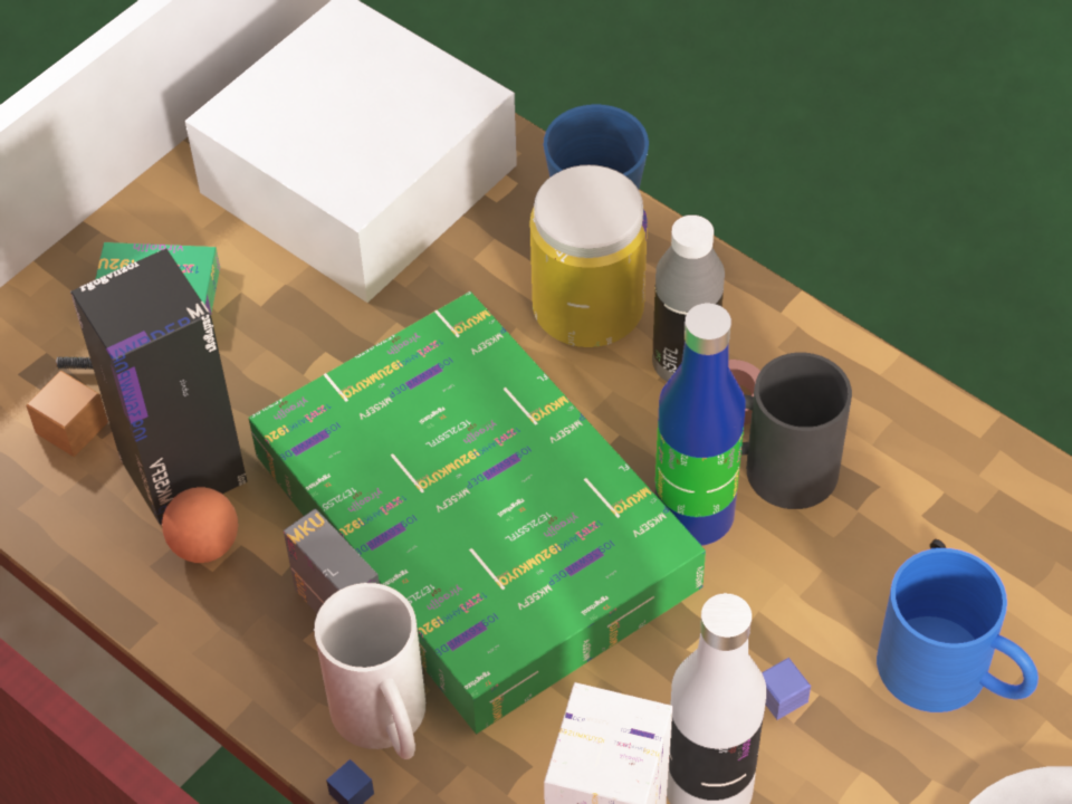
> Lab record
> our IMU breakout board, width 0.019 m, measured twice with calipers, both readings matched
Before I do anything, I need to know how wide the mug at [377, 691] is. 0.06 m, roughly.
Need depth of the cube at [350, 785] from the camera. About 1.52 m.
